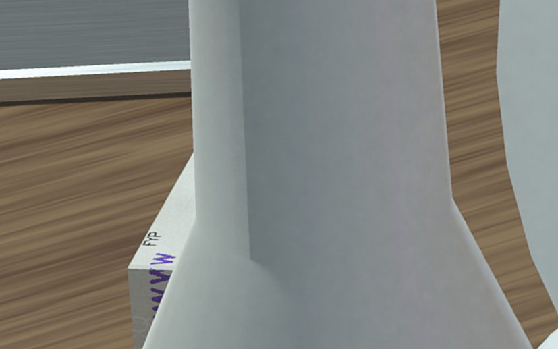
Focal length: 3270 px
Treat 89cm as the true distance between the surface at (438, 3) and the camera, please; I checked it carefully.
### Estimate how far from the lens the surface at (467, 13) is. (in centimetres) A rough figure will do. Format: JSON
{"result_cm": 88}

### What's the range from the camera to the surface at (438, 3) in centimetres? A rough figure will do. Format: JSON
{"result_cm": 89}

